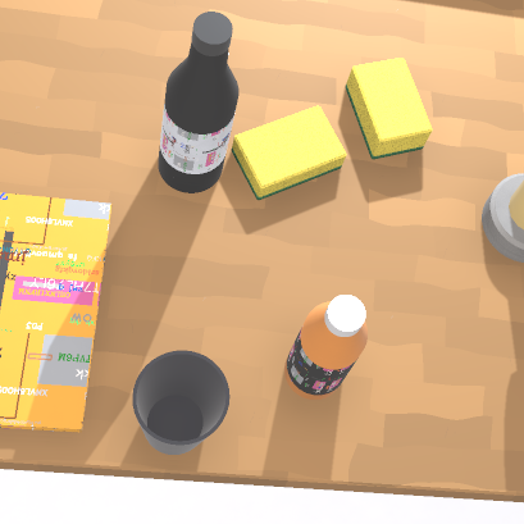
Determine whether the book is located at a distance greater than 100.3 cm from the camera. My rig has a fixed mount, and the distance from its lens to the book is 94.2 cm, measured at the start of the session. No.
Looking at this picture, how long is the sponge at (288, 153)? 9.5 cm.
